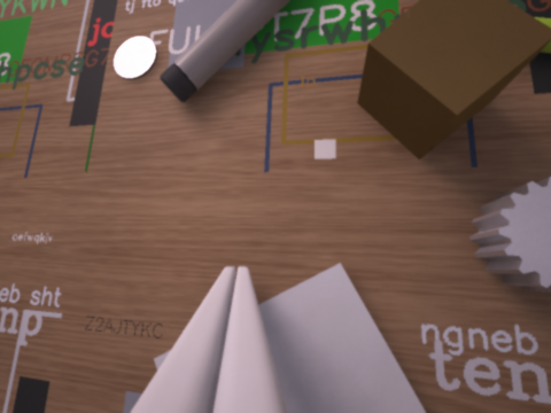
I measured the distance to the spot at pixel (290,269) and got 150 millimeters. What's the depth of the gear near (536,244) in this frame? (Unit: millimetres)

115

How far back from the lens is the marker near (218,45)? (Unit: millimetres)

166

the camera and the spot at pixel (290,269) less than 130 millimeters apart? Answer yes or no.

No

